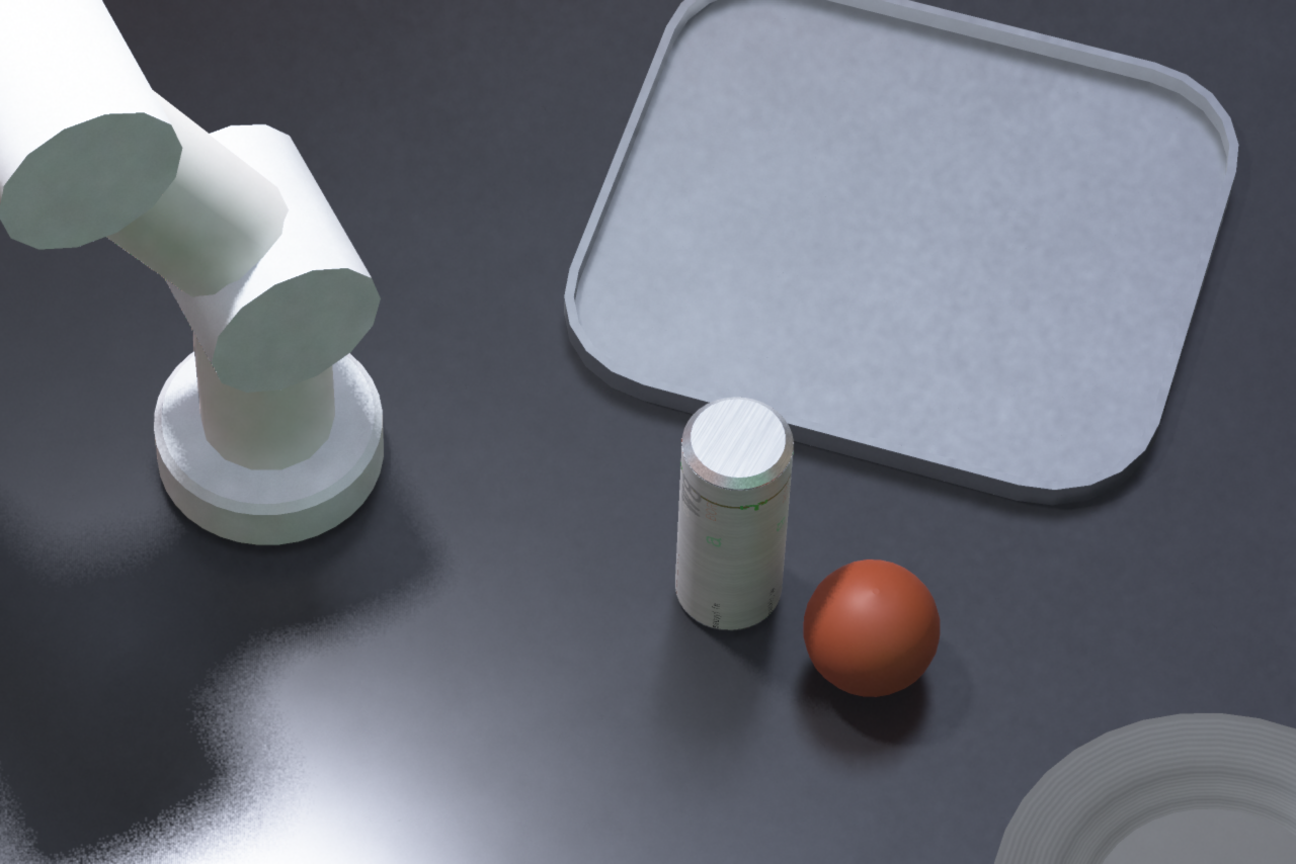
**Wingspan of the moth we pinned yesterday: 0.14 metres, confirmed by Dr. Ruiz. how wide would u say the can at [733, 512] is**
0.05 metres

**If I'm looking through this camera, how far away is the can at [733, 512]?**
2.29 metres

